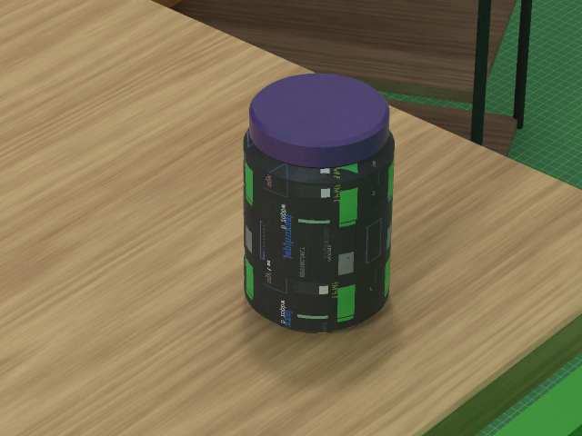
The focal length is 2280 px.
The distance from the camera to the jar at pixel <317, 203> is 106.7 cm.
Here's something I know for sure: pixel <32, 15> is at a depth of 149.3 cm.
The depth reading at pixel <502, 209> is 130.6 cm.
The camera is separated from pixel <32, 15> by 149.3 cm.
